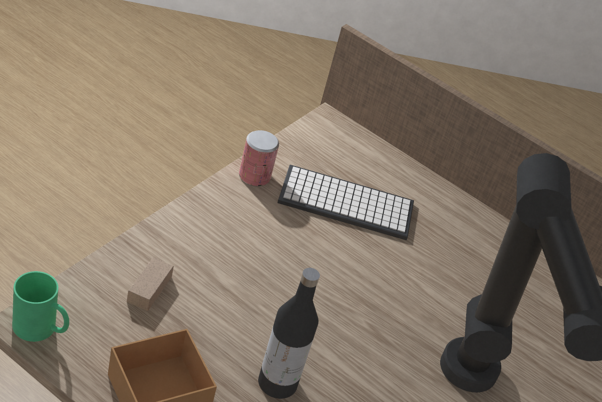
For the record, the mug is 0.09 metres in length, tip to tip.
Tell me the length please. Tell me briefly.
The true length of the mug, not its pixel size, is 0.09 metres.
